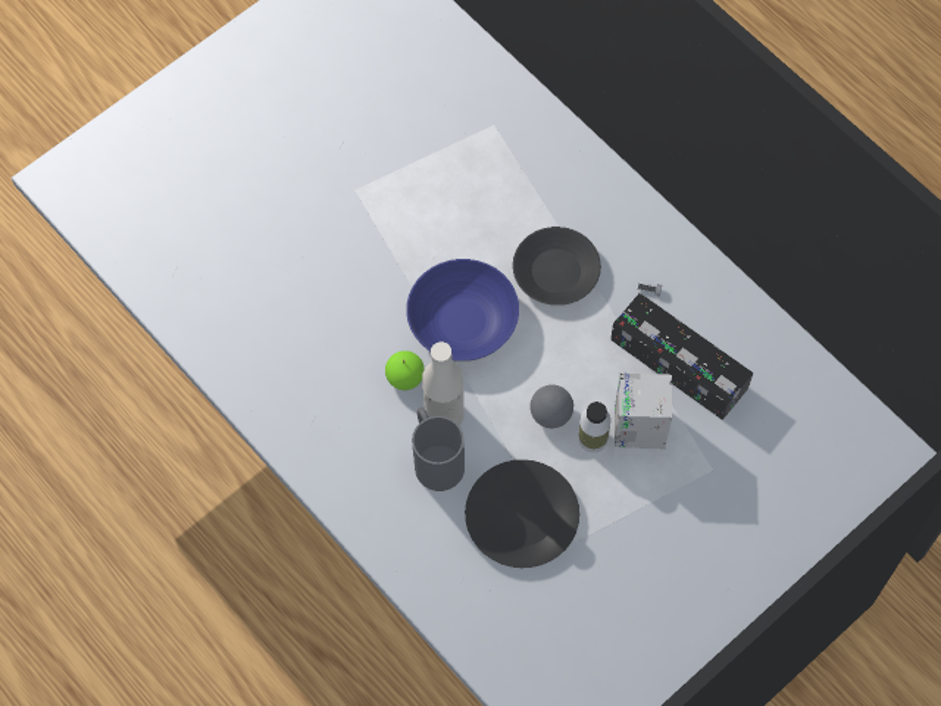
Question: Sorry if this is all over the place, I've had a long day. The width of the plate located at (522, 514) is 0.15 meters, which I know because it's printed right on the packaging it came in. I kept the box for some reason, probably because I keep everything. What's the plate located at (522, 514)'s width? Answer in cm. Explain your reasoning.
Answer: Real size = 15.0 cm (as stated)
There's nothing to calculate: the width is 15.0 cm.
